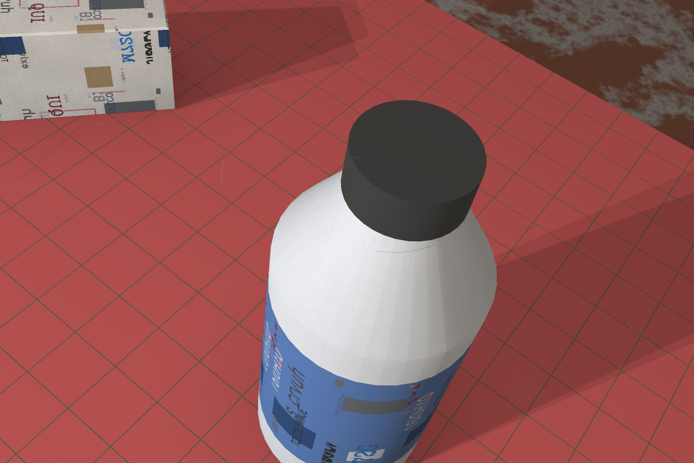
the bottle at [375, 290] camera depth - 16.5 centimeters
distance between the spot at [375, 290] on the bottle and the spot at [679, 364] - 18.2 centimeters
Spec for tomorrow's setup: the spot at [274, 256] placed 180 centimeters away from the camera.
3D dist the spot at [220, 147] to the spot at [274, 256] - 15.7 centimeters
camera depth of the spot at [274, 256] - 18.3 centimeters
